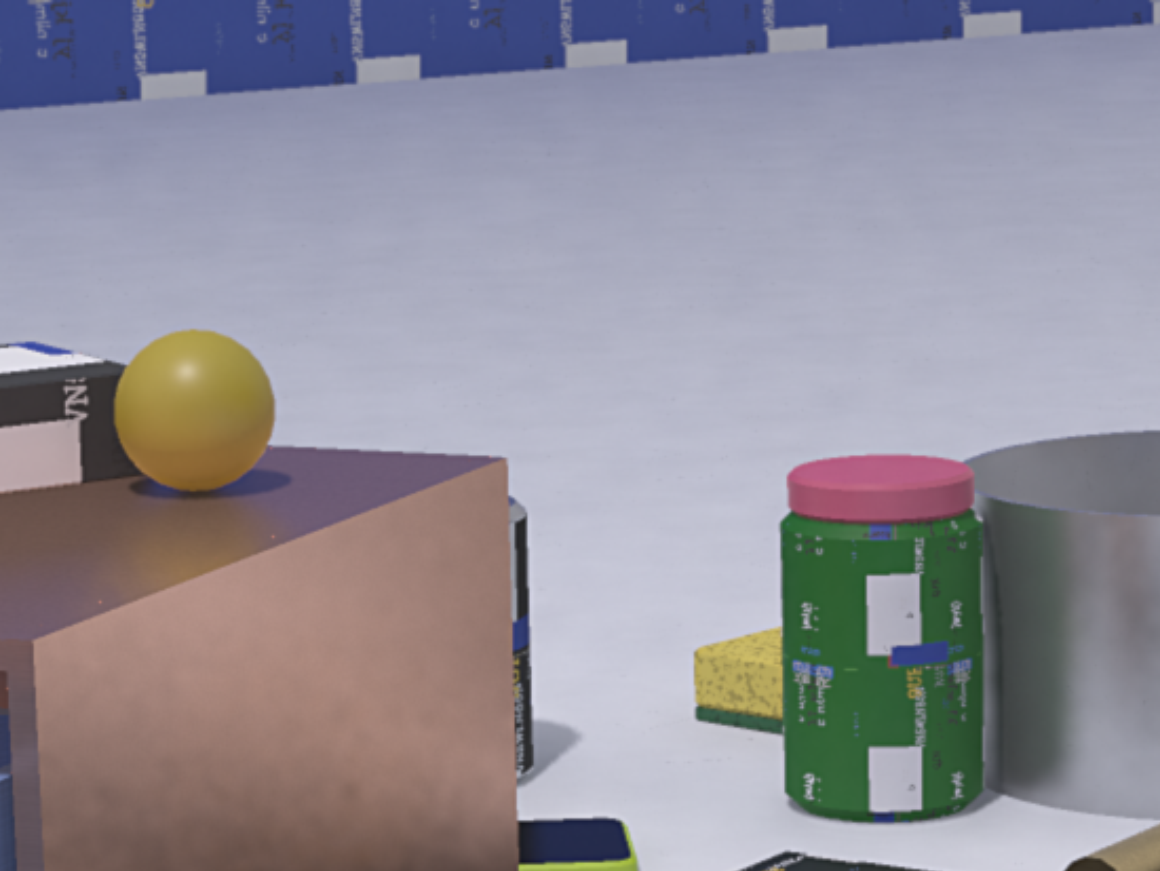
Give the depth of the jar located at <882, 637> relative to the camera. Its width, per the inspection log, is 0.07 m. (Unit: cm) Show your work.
Physical span ≈ 7.0 cm, as given
Edge pixels: (783, 640), (981, 637)
Span in the image = √((981 - 783)² + (640 - 637)²) = 198 px
Focal length ≈ 4900 px
Depth = focal length × physical span / span in the image = 4900 × 7.0 / 198 = 173.2 cm
